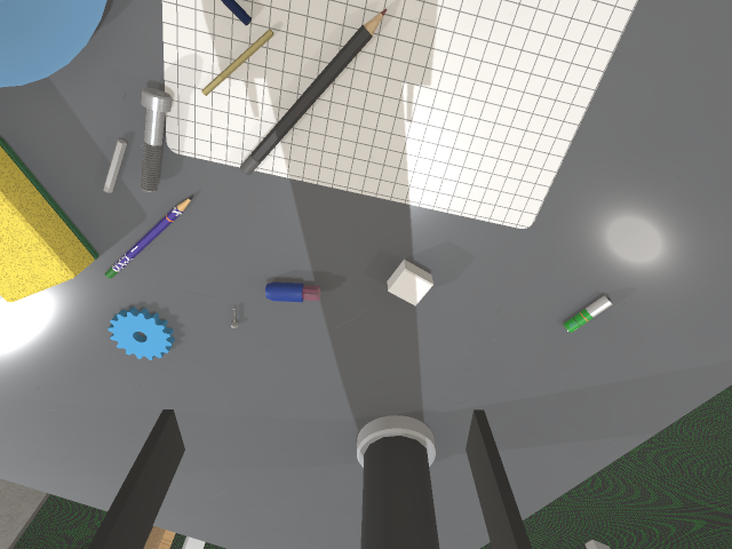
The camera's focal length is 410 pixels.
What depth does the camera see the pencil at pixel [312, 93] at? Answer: 28 cm
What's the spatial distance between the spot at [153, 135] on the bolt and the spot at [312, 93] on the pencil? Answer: 12 cm
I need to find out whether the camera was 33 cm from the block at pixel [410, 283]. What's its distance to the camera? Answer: 35 cm
